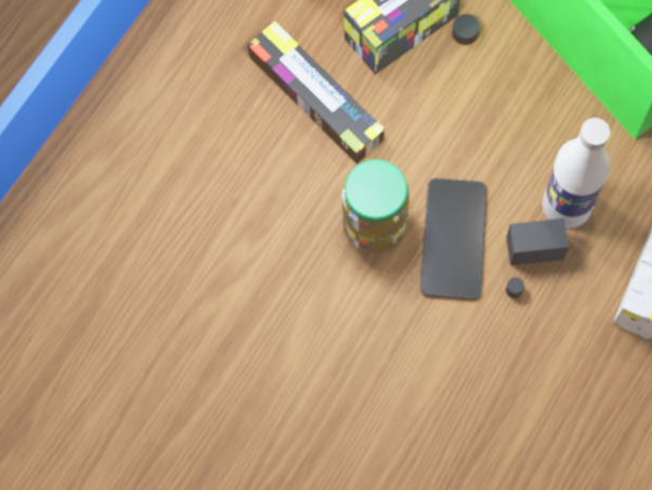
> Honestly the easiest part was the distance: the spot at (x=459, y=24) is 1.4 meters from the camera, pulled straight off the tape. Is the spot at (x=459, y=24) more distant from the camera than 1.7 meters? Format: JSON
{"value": false}
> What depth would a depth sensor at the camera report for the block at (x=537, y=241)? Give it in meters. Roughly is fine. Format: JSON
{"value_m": 1.3}
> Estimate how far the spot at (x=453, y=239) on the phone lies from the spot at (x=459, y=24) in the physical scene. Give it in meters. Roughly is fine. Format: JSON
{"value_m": 0.2}
